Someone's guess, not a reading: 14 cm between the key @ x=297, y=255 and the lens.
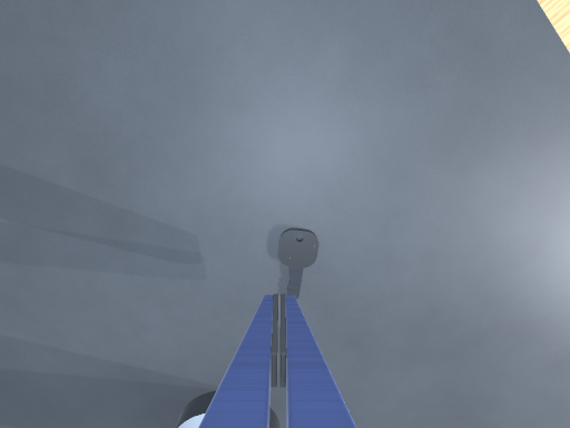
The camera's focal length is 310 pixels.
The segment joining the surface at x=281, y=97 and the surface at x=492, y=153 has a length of 10.3 cm.
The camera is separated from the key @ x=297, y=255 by 16 cm.
